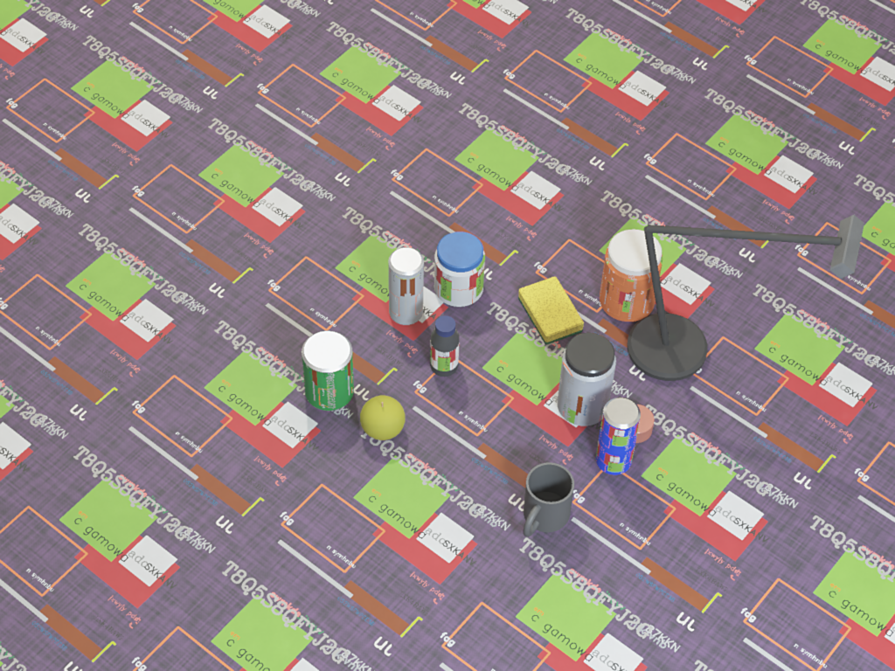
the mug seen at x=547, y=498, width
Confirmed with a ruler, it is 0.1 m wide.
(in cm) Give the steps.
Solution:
Actual size ≈ 10.0 cm (given)
So the width is 10.0 cm.
